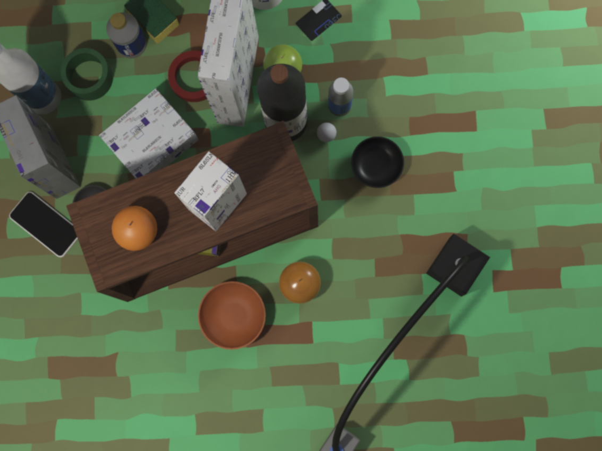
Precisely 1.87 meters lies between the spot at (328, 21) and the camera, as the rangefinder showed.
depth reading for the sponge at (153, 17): 1.84 meters
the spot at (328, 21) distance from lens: 1.87 meters
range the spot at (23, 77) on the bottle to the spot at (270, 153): 0.5 meters
